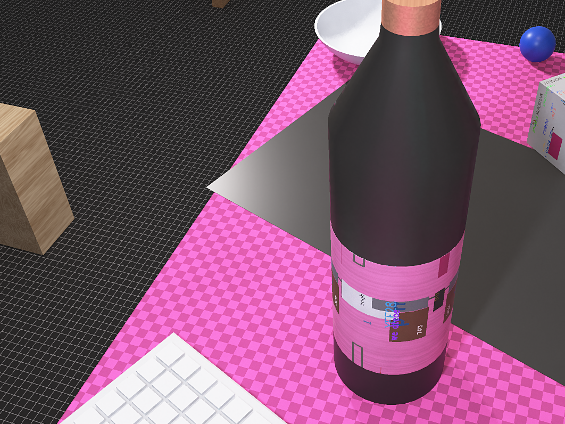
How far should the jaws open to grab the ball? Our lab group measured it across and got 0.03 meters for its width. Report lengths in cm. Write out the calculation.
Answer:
Physical span ≈ 3.0 cm (given)
So the width is 3.0 cm.
